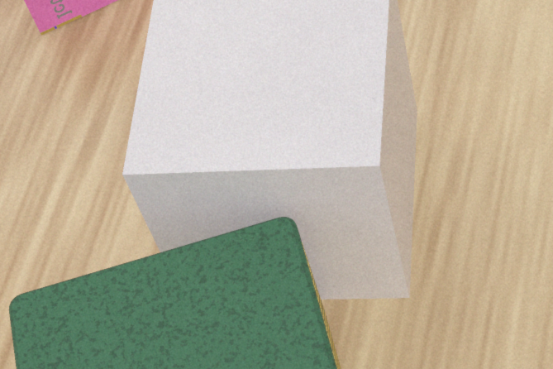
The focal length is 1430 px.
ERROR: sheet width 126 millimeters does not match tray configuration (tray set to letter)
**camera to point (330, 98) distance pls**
291 millimeters

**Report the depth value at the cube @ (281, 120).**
290 millimeters

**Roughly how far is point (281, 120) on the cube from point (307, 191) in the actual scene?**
15 millimeters

